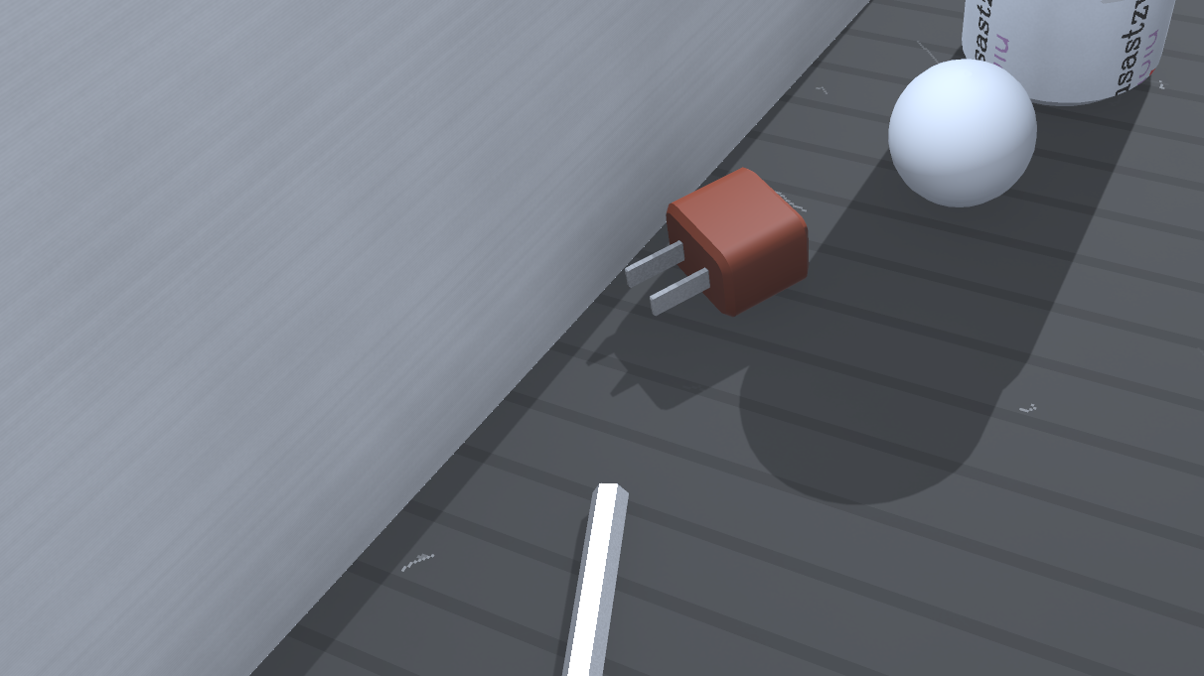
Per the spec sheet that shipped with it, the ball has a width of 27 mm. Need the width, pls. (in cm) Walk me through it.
Physical size ~ 2.7 cm, as given
No estimate is needed, so the answer is 2.7 cm.
